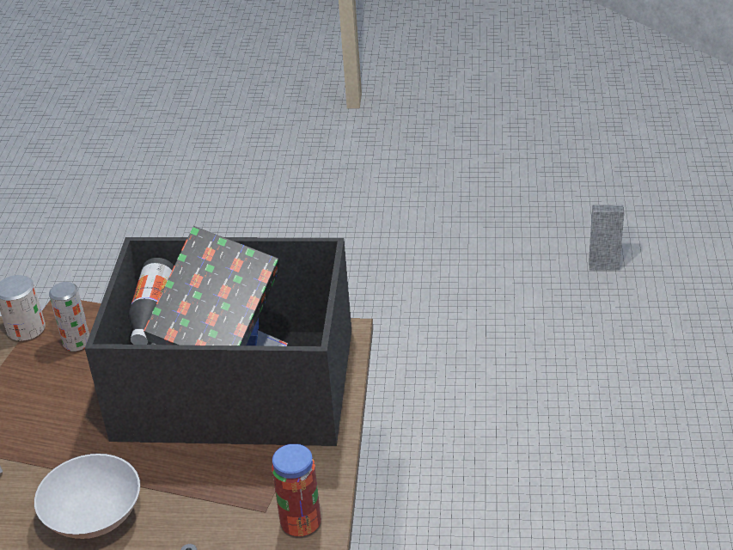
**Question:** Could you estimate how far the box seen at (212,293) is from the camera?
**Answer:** 217 centimeters or so.

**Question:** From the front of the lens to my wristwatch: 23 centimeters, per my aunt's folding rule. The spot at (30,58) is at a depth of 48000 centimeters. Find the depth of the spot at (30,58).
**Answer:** 48000 centimeters can't be right. It looks like about 489 centimeters.

